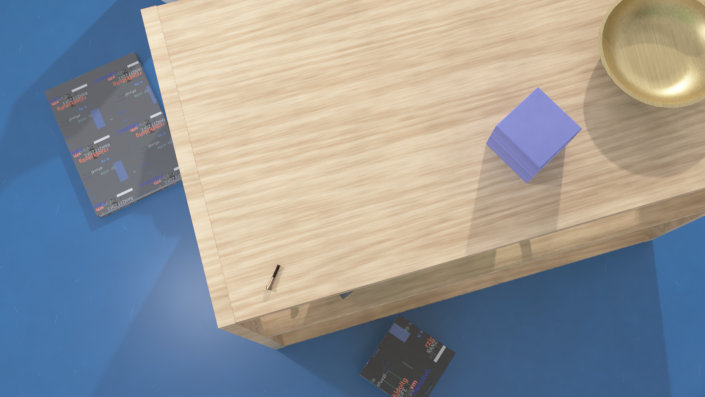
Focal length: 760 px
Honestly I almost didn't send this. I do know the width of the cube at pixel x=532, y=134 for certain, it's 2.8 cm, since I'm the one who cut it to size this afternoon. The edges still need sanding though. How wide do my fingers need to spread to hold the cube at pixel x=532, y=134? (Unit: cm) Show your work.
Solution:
True size = 2.8 cm (as stated)
There's nothing to calculate: the width is 2.8 cm.
